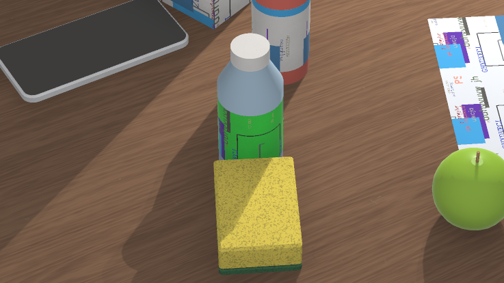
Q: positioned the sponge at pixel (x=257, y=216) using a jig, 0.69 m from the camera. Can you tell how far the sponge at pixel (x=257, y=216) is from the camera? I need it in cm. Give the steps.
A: Depth: about 69.0 cm, as given
No estimate is needed, so the answer is 69.0 cm.
